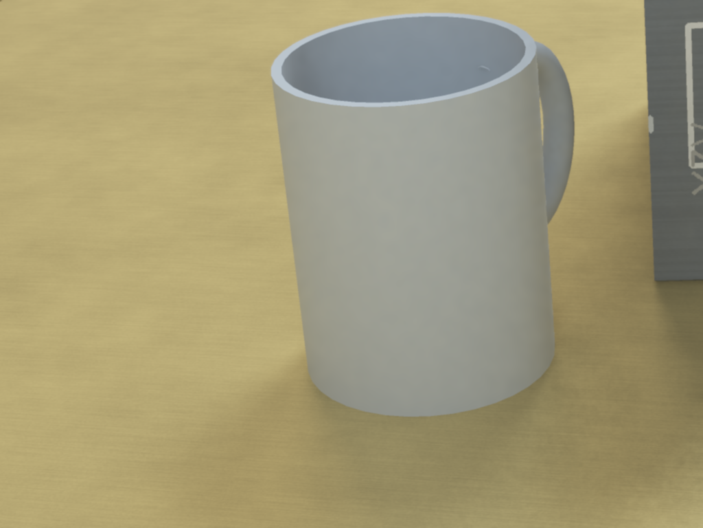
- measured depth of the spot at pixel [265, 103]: 0.819 meters
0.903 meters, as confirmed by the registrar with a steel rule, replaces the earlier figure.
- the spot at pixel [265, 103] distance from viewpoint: 0.903 meters
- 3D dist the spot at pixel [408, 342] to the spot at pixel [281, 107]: 0.084 meters
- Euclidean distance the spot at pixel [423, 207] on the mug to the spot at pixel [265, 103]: 0.312 meters
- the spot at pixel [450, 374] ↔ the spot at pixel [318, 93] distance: 0.105 meters
